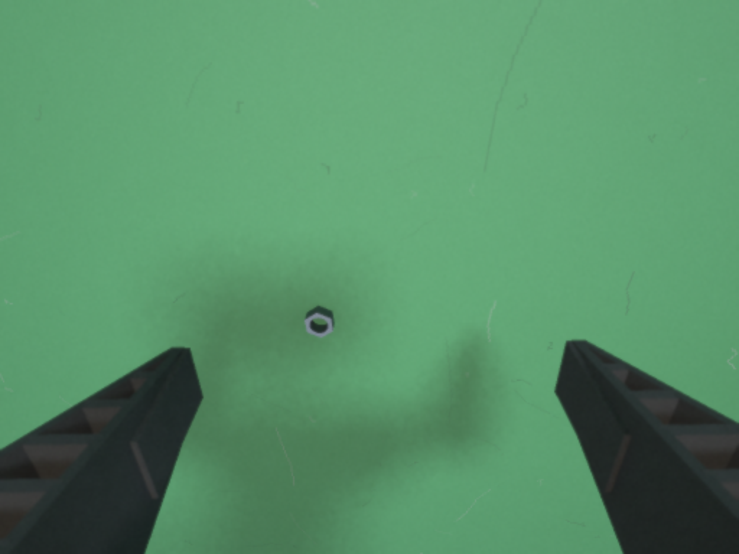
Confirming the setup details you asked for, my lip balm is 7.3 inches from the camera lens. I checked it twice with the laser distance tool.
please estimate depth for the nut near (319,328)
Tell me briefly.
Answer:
Approximately 6.6 inches.
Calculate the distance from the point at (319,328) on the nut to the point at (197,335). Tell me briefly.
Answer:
The distance is about 1.9 inches.
